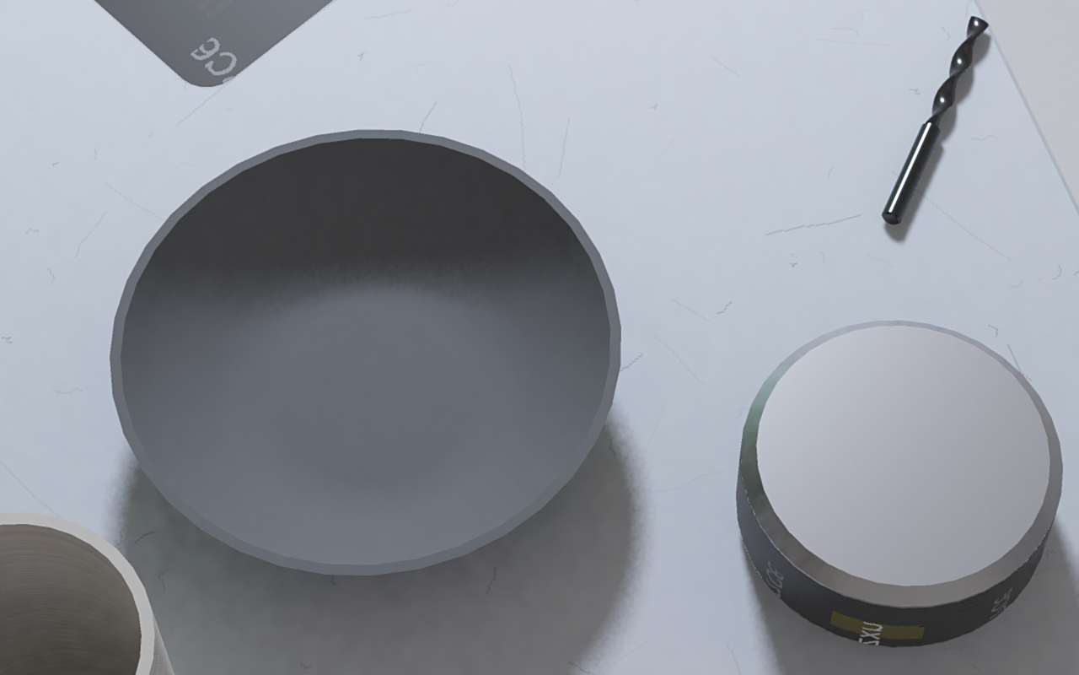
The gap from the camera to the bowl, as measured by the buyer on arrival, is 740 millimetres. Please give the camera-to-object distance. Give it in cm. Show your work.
Depth = 74.0 cm (your figure)
There's nothing to calculate: the depth is 74.0 cm.
